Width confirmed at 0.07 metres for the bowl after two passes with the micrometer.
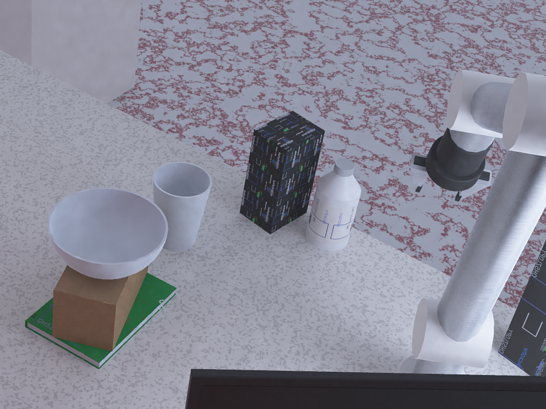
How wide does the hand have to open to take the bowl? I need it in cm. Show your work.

Physical span = 7.0 cm (given)
No estimate is needed, so the answer is 7.0 cm.
